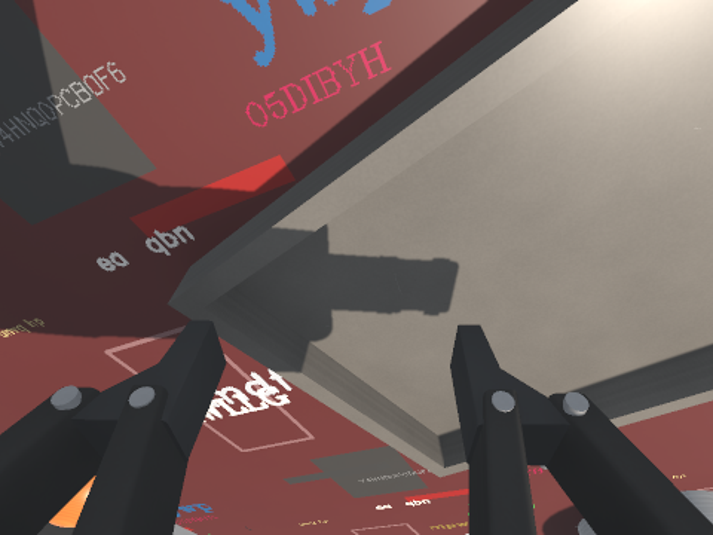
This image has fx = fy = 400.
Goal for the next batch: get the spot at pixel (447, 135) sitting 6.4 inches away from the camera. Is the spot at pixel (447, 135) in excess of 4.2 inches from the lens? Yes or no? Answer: no
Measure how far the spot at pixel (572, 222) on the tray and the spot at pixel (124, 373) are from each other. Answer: about 6.9 inches
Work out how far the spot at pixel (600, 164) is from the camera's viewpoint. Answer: about 3.6 inches
